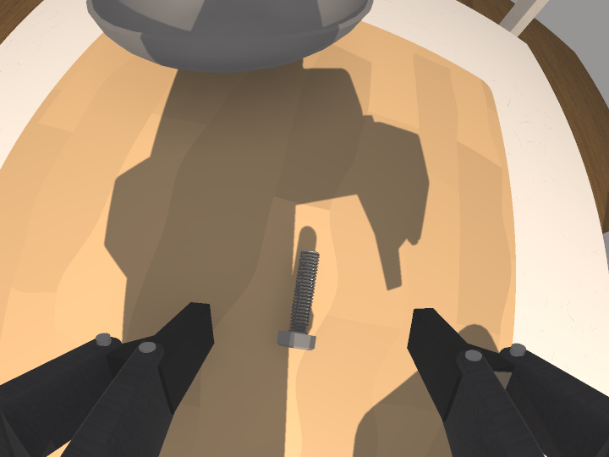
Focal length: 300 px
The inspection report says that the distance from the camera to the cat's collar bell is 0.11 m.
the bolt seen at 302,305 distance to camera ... 0.107 m
